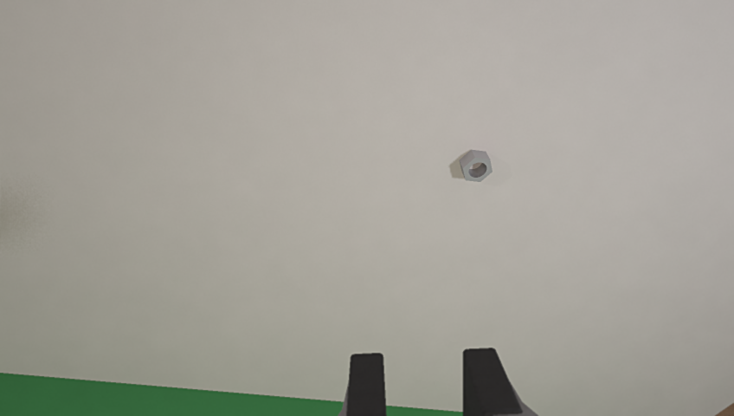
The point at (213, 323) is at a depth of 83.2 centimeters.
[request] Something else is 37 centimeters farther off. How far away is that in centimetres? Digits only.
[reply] 120.2
